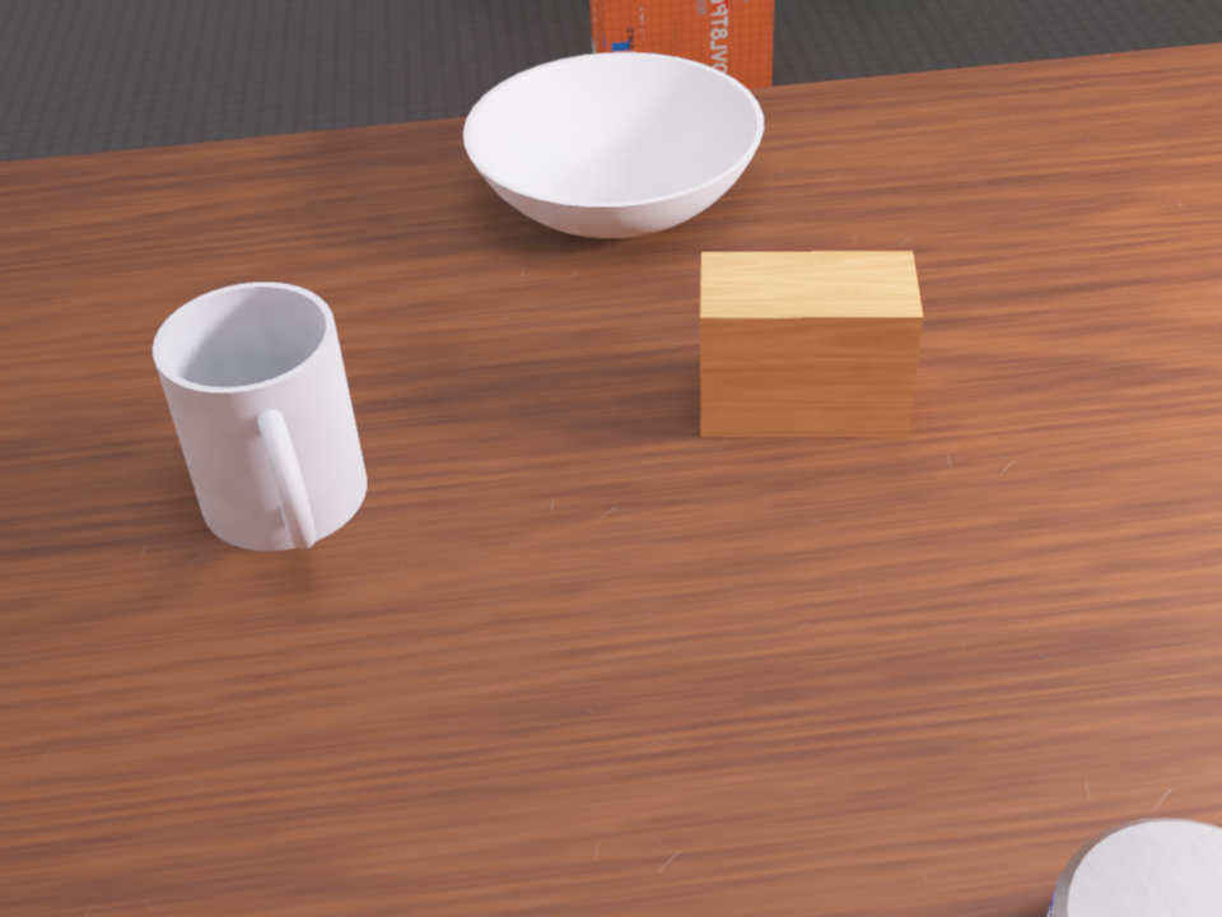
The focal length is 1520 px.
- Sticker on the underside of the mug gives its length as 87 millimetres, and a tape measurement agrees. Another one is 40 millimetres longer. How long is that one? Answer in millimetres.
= 127
